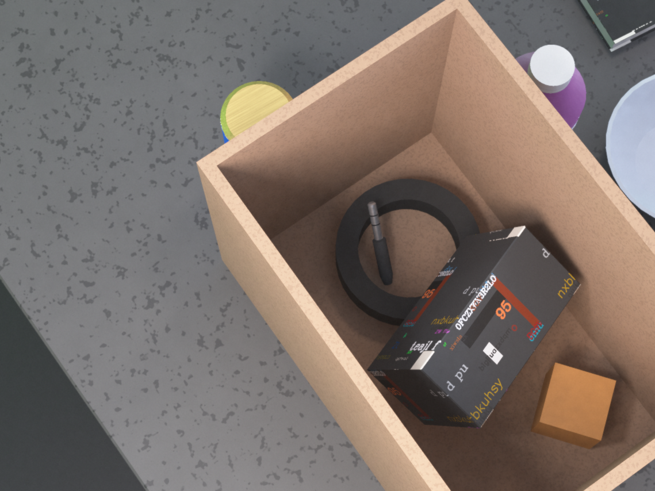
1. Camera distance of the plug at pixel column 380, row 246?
40.1 in
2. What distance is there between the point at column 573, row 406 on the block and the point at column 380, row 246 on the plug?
7.2 in
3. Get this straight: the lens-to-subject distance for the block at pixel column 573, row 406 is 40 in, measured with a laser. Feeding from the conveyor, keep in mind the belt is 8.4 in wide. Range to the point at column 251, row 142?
34.7 in
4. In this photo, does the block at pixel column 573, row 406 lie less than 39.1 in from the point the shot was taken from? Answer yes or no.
No
